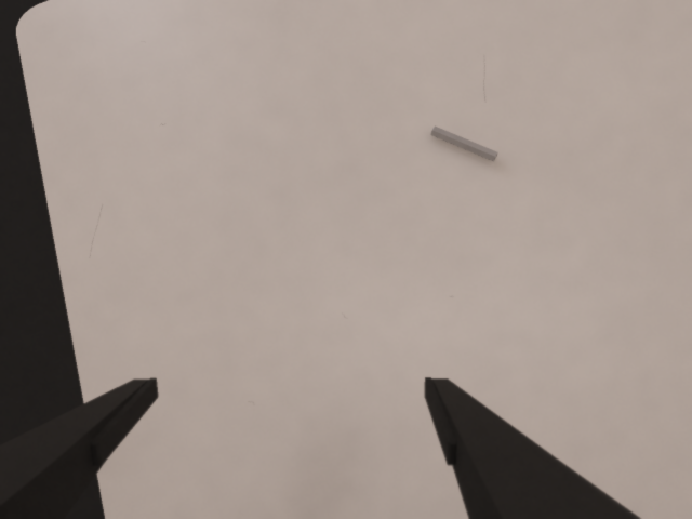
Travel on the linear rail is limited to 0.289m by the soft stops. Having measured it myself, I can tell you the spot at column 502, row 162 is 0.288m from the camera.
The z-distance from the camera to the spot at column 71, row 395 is 0.271m.
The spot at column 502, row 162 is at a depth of 0.288m.
